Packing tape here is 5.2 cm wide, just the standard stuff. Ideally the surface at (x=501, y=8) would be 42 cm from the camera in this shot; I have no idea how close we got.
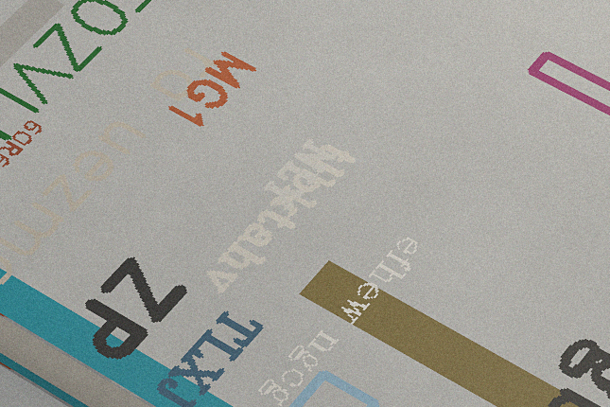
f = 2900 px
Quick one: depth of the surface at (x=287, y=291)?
47.8 cm

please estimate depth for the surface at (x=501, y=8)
51.8 cm

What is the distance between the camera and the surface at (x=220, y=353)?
47 cm

